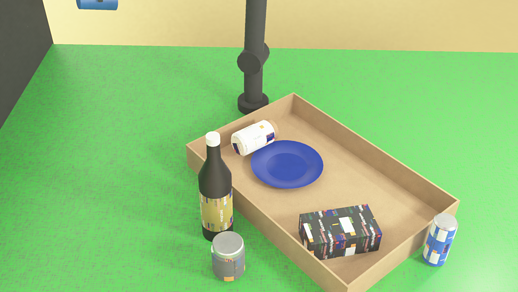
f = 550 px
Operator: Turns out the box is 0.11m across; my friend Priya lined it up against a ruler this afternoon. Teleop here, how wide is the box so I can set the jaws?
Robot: 0.11m
